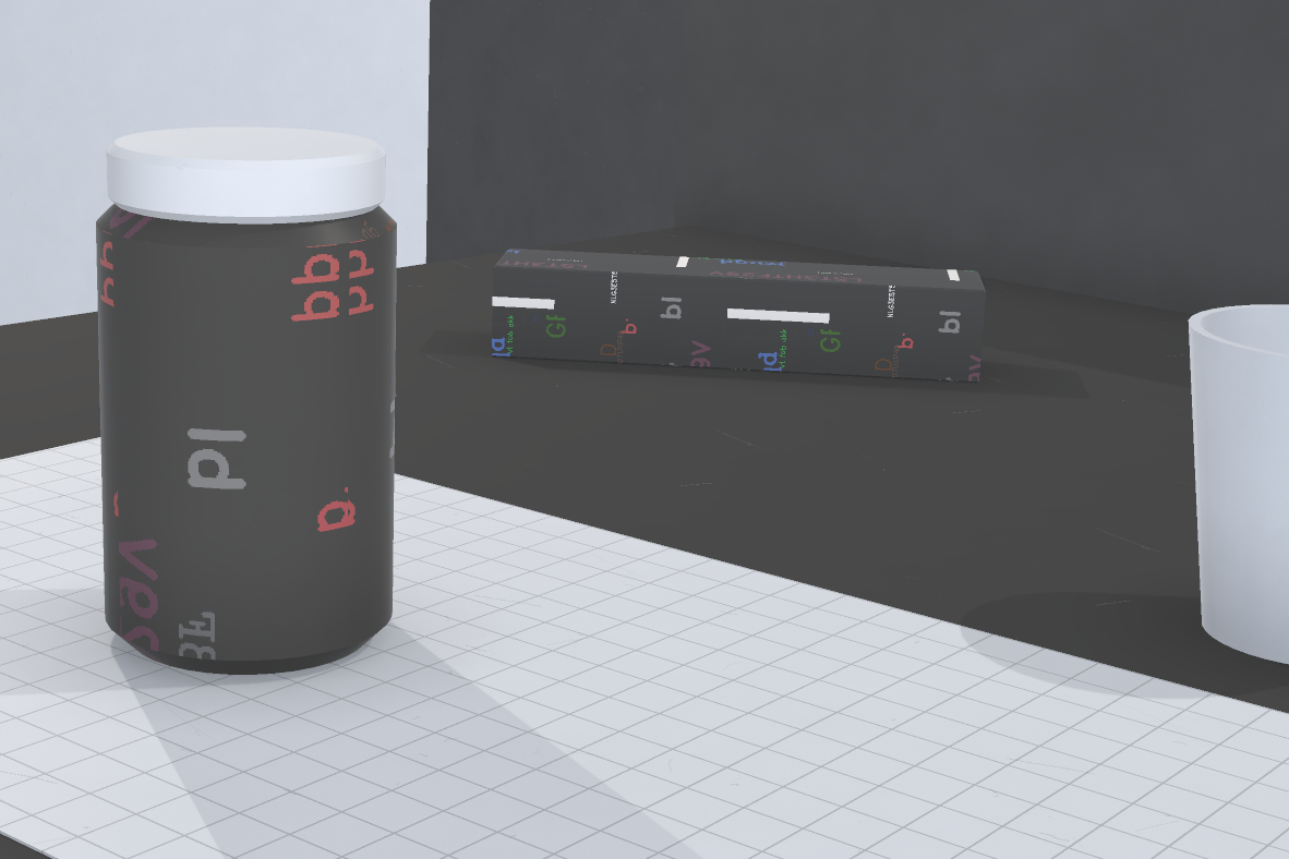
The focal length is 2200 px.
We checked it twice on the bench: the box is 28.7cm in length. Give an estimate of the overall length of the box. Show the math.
True span = 28.7 cm (your figure)
So the length is 28.7 cm.
